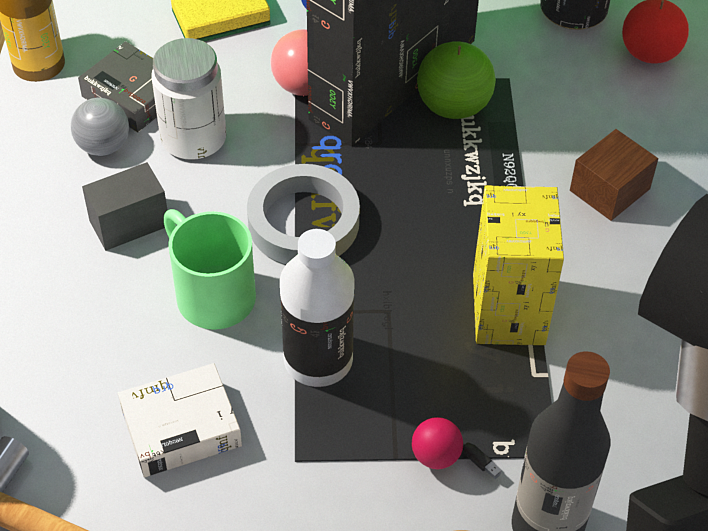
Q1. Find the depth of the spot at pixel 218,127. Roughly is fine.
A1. I'd say 1.38 metres.

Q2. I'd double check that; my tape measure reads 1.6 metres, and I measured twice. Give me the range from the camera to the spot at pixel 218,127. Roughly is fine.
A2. 1.6 metres from the camera.

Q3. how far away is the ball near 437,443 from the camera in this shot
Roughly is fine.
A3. Depth: 1.34 metres.

